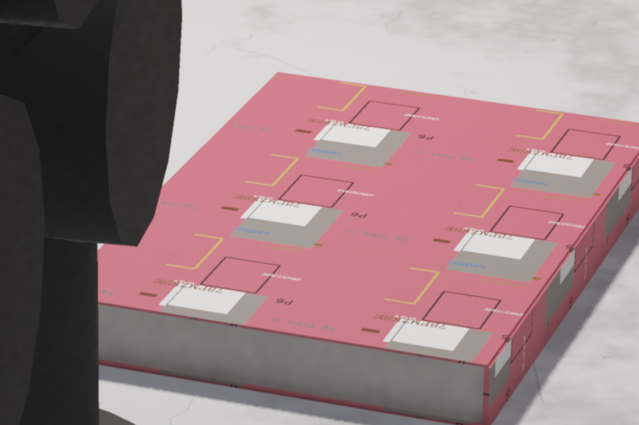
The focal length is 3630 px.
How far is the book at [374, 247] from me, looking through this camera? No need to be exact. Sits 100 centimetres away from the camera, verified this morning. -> 100 centimetres
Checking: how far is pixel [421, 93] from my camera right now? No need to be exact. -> 111 centimetres
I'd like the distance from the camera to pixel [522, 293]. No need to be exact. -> 97 centimetres
